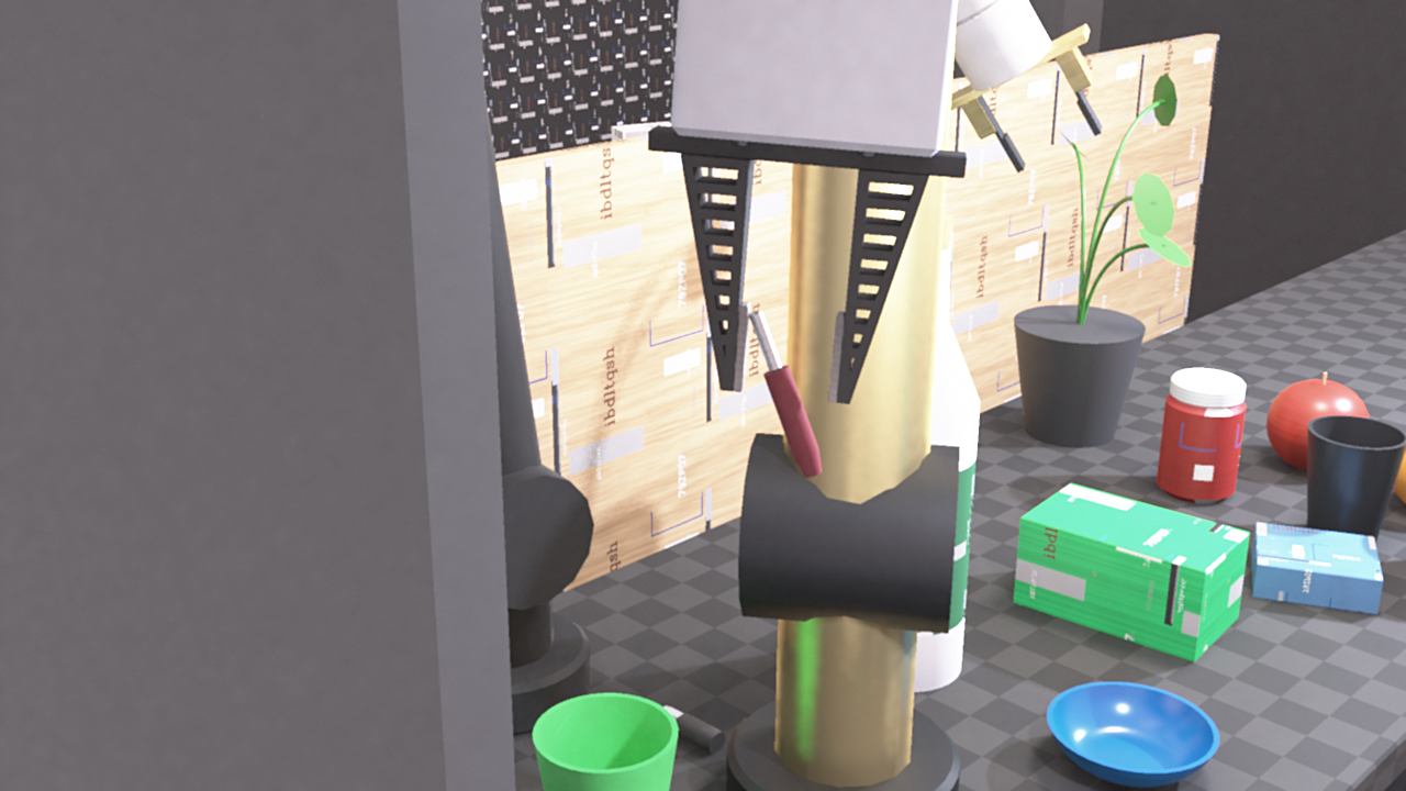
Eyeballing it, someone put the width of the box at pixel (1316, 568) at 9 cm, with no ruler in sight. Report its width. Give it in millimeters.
86
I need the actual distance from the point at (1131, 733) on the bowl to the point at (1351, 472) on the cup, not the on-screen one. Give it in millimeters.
346
